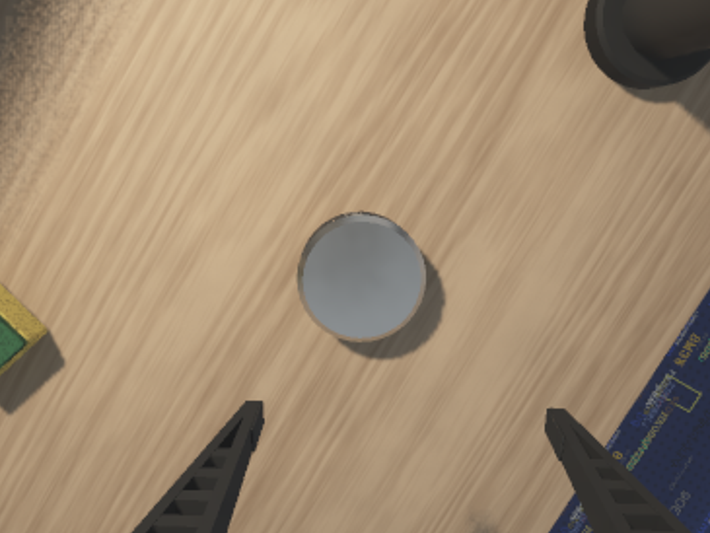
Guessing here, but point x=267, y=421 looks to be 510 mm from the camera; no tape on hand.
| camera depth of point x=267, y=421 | 401 mm |
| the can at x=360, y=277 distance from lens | 348 mm |
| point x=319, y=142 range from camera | 365 mm |
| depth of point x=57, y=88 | 350 mm |
